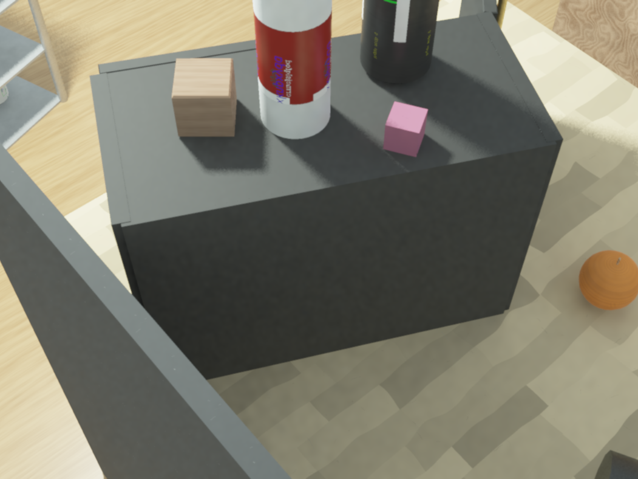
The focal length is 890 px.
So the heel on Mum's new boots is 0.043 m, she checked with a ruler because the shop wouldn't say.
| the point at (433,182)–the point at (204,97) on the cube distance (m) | 0.2 |
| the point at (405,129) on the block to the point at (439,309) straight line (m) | 0.26 |
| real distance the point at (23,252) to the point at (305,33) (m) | 0.36 |
